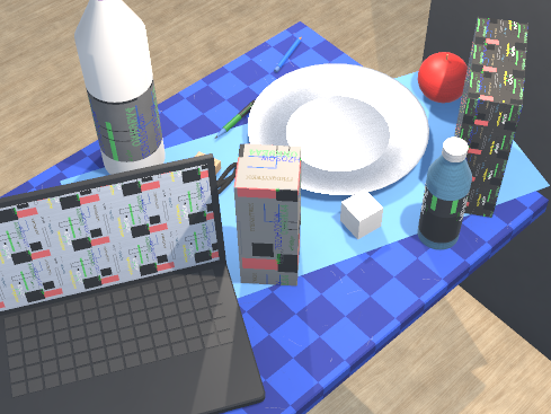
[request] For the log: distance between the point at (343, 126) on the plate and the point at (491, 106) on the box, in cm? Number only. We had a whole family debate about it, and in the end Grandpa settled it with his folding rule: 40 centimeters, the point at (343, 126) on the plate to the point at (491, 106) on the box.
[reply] 40
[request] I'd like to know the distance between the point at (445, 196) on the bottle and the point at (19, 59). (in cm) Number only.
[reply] 261.3
